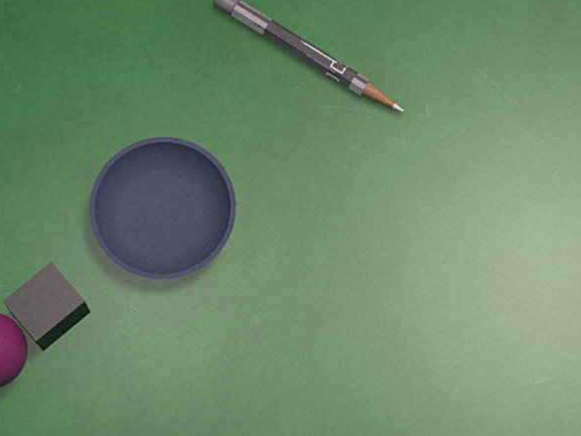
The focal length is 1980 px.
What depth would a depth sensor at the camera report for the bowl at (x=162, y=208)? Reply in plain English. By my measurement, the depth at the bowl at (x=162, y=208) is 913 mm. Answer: The bowl at (x=162, y=208) is at a depth of 913 mm.
